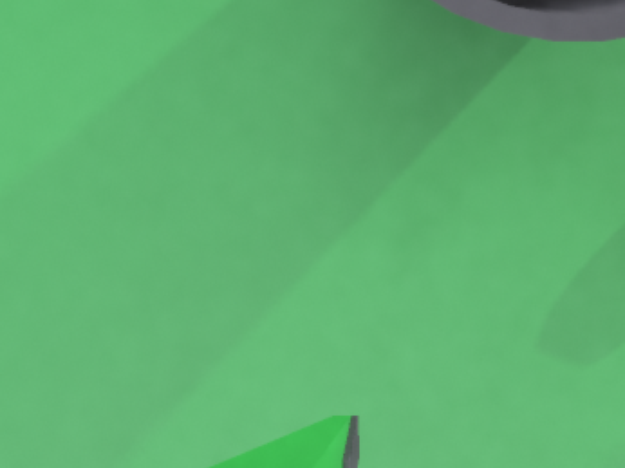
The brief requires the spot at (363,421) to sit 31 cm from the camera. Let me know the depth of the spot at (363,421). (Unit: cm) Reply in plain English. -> The camera sees the spot at (363,421) at a depth of 19 cm.
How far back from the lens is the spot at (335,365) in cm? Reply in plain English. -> The distance from the camera to the spot at (335,365) is 18.8 cm.
